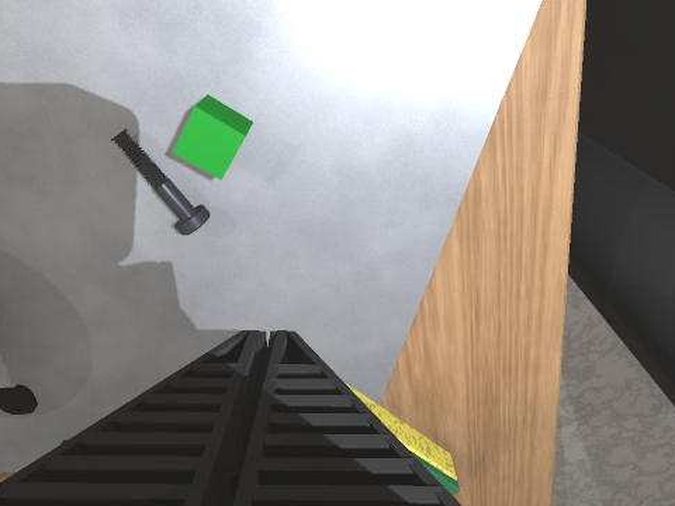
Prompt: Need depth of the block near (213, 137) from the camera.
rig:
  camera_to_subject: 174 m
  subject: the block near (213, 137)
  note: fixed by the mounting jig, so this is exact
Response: It looks closer to 174 millimetres, so I'd double-check that 174 m.

